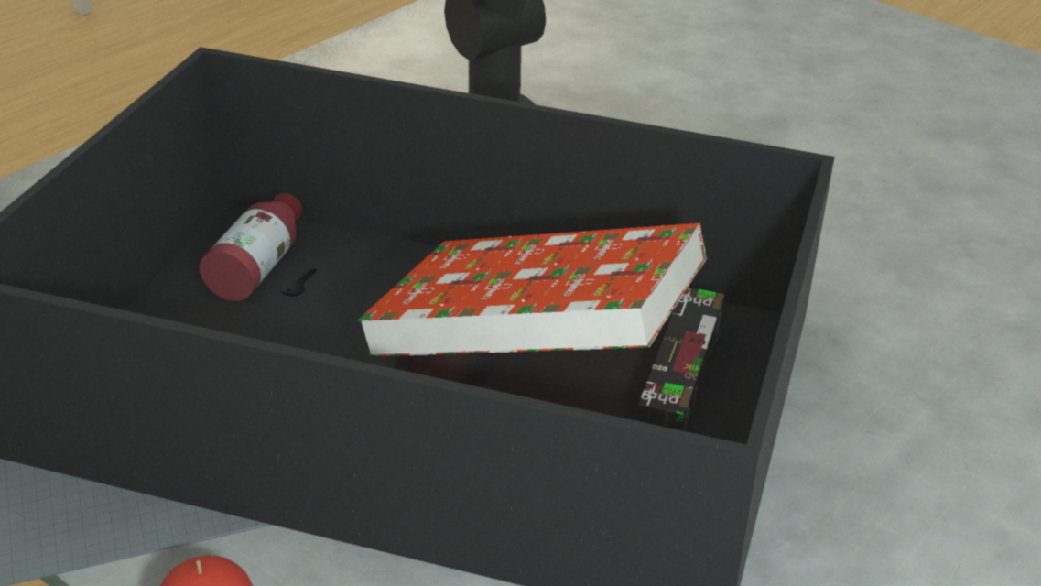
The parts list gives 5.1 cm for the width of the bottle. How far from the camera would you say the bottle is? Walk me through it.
Real size ~ 5.1 cm (from the question)
Opposite edges: (233, 225), (275, 263)
Apparent size = sqrt((275 - 233)**2 + (263 - 225)**2) = 57 px
Focal length ~ 1330 px
Depth = focal length * real size / apparent size = 1330 * 5.1 / 57 = 119.0 cm
